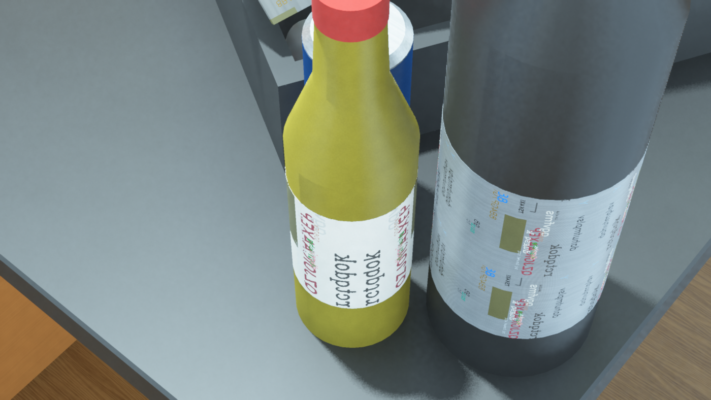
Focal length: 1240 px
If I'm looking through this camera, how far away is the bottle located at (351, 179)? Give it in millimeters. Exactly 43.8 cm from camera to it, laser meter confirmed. 438 millimetres
